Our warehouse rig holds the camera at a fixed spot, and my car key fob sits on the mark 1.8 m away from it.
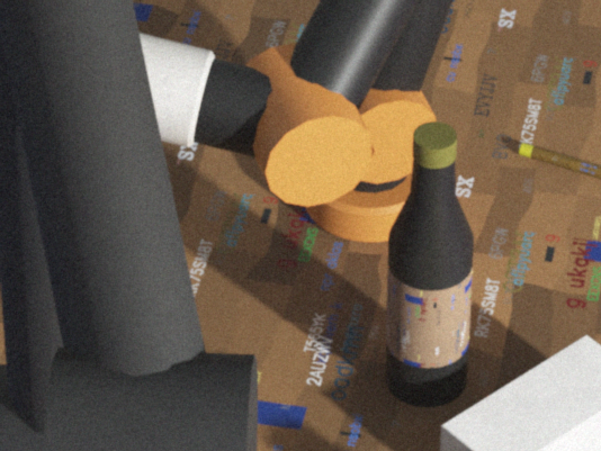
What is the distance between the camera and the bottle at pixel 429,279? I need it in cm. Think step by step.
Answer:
True span ≈ 5.8 cm
Edge pixels: (388, 262), (472, 265)
Span in the image = √((472 − 388)² + (265 − 262)²) = 84 px
Focal length ≈ 2920 px
Depth = focal length × true span ÷ span in the image = 2920 × 5.8 ÷ 84 = 201.6 cm
